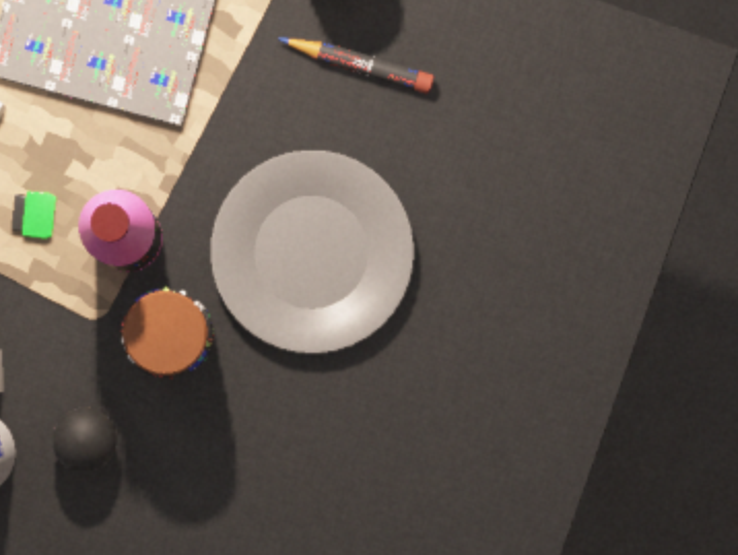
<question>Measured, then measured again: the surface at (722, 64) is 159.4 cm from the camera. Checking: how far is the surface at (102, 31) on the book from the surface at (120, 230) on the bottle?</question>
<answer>28.9 cm</answer>
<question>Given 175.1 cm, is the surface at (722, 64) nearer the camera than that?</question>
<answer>yes</answer>
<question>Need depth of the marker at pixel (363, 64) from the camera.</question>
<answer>154.7 cm</answer>
